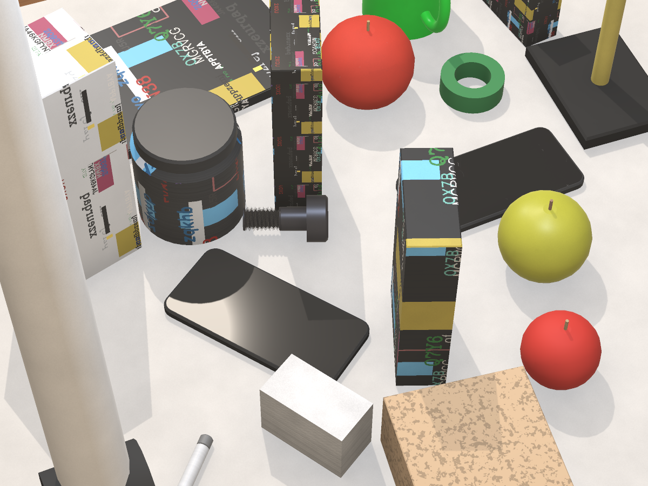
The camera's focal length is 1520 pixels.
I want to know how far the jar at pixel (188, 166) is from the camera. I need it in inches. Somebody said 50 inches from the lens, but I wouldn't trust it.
Approximately 45.2 inches.
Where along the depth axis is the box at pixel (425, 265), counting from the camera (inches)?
Approximately 40.3 inches.
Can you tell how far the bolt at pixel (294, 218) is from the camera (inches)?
Approximately 47.5 inches.
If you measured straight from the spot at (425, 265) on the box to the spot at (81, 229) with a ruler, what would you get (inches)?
Approximately 11.3 inches.
